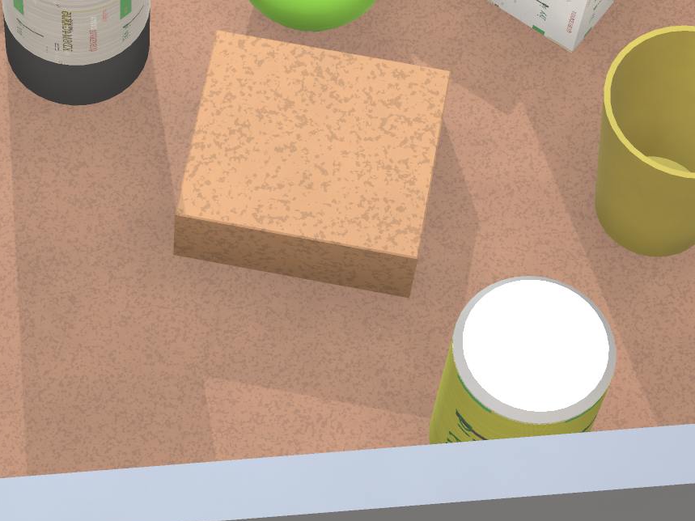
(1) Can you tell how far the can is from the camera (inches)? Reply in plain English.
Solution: Roughly 45.8 inches from the viewpoint.
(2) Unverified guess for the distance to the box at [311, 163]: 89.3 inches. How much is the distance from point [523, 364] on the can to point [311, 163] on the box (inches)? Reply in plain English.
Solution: 7 inches
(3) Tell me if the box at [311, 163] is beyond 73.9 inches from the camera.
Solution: No
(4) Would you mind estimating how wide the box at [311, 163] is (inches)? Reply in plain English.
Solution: Probably around 4.7 inches.
